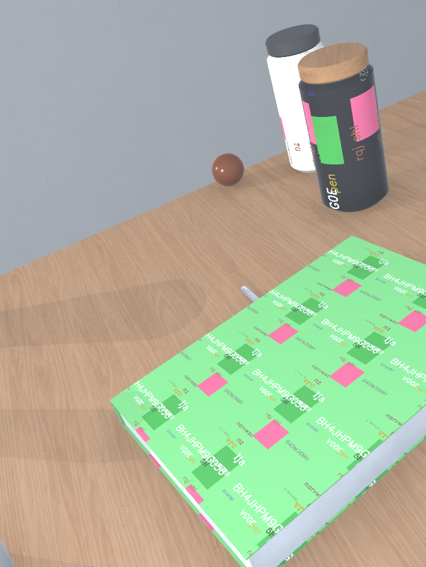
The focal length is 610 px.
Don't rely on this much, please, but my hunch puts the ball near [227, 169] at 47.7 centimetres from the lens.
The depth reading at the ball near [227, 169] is 70.8 centimetres.
